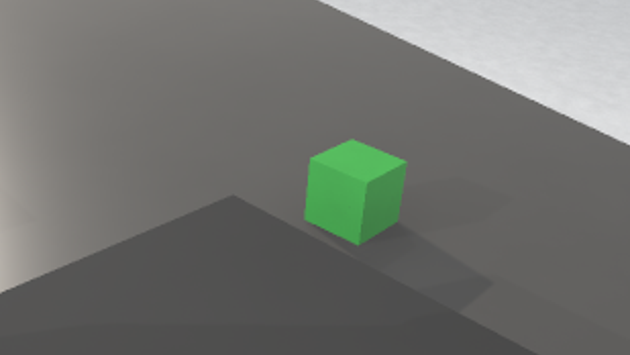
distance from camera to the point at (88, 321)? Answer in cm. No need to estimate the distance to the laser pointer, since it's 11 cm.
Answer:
24.4
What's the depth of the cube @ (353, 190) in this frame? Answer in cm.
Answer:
40.9
